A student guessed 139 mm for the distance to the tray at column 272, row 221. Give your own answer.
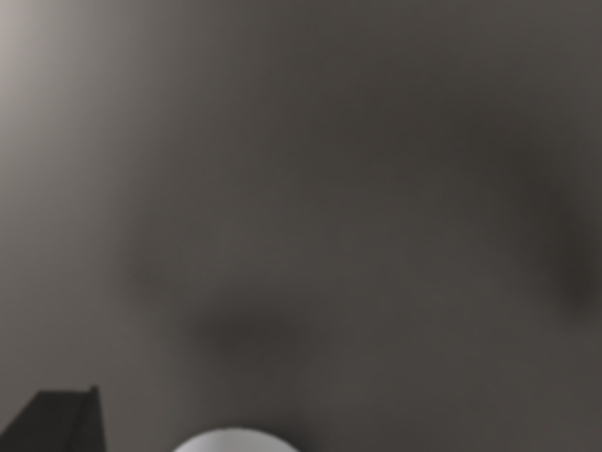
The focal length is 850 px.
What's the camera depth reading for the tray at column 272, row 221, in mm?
131
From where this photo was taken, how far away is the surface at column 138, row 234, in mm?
132
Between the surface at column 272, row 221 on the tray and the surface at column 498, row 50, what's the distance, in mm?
41
